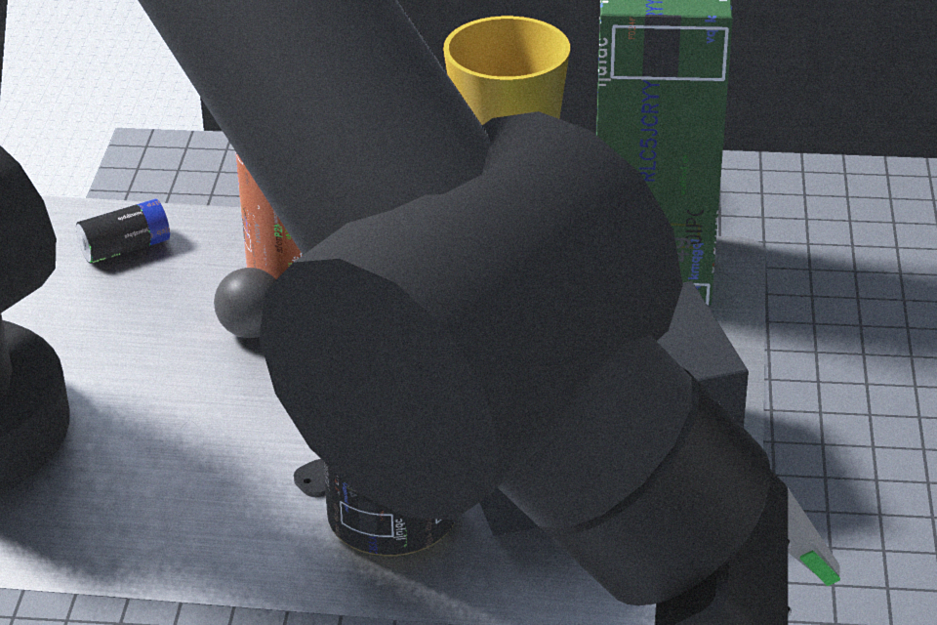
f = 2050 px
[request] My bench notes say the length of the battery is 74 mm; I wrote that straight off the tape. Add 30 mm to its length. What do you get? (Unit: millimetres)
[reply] 104 mm
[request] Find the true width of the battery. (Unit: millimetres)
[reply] 35 mm
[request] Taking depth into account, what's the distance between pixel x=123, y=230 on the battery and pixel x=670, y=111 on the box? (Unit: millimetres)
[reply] 467 mm
